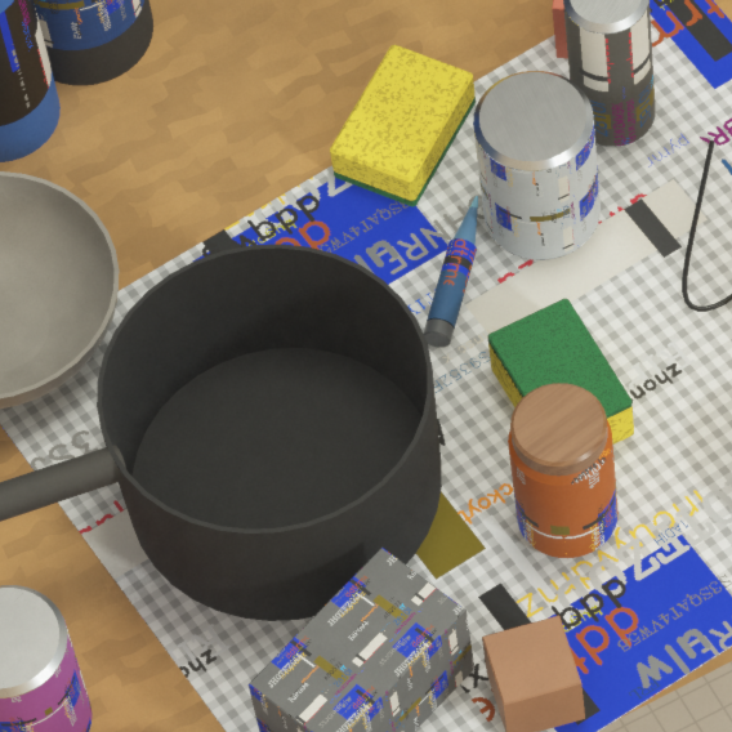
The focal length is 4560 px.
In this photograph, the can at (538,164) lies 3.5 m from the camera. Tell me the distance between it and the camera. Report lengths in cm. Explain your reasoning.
Depth = 350.0 cm (as stated)
There's nothing to calculate: the depth is 350.0 cm.
